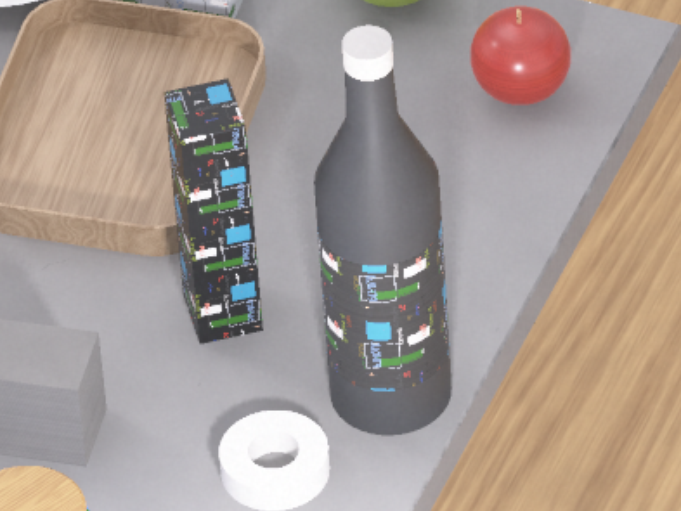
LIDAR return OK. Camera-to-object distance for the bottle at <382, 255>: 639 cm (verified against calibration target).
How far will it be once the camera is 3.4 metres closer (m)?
2.99 metres
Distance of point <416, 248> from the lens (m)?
about 6.4 metres
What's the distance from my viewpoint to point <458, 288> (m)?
about 6.66 metres
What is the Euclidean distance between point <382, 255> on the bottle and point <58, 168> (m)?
about 0.49 metres
